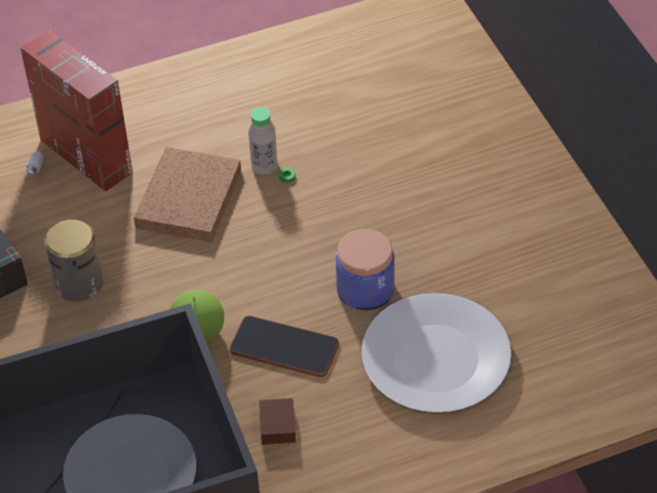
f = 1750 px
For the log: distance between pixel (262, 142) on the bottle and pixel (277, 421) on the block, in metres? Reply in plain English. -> Roughly 0.5 m.
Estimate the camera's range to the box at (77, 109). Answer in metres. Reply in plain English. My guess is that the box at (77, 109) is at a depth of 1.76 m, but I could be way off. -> Looks like 2.66 m.
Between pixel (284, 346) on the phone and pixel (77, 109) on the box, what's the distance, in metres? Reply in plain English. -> roughly 0.49 m
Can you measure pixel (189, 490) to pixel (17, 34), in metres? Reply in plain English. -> 2.06 m or so.
